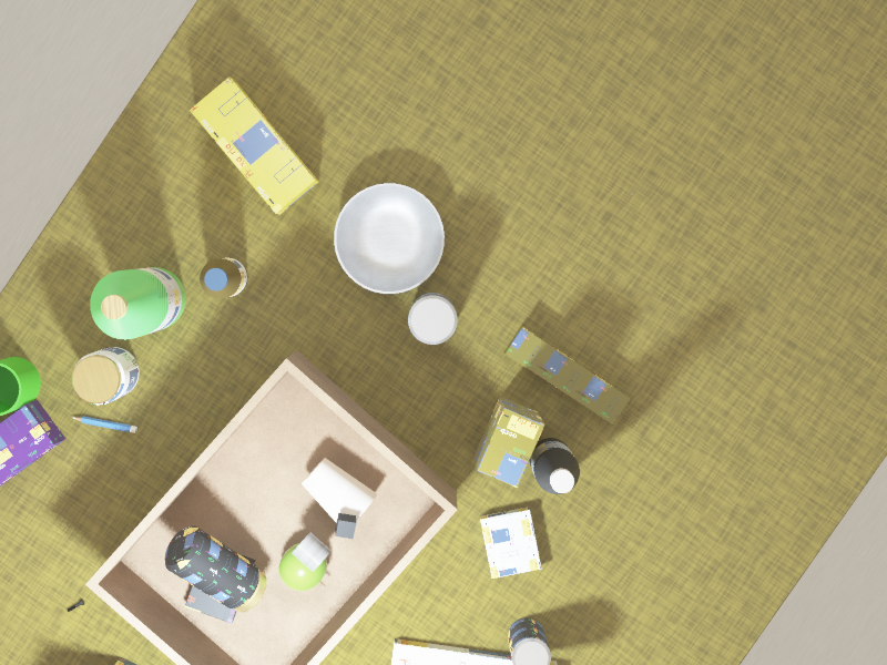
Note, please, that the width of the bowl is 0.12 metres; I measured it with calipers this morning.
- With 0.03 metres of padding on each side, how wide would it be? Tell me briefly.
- It works out to 0.18 metres.
